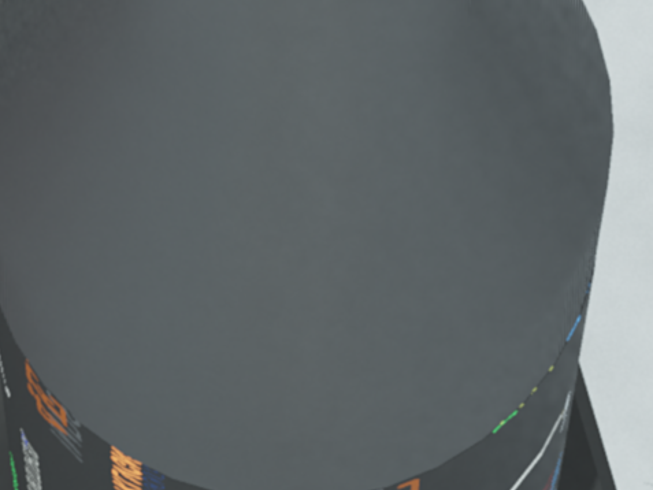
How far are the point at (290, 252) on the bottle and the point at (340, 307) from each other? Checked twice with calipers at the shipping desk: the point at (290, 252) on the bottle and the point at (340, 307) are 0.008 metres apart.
0.008 metres

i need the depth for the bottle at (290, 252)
~0.429 metres

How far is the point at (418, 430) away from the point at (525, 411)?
~0.019 metres

